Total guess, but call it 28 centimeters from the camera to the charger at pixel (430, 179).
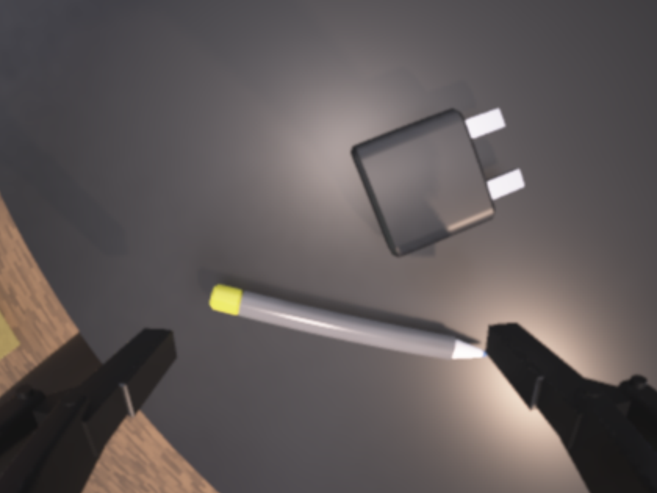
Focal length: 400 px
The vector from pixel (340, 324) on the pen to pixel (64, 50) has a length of 15.9 centimeters.
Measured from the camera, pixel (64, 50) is 12.6 centimeters away.
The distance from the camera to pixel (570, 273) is 14.5 centimeters.
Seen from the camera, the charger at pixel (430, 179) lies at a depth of 11.8 centimeters.
